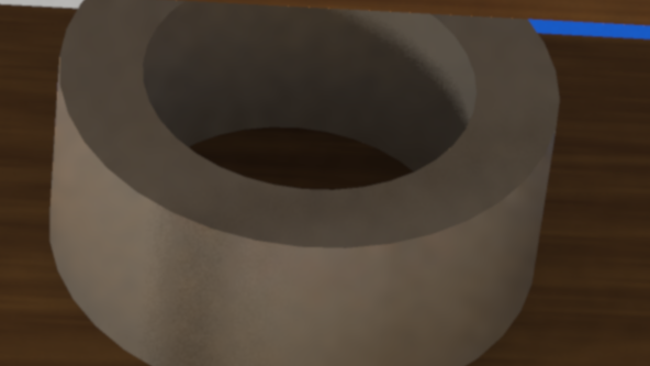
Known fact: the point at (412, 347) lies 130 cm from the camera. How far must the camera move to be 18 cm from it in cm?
112 cm.
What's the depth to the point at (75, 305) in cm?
132.7 cm.
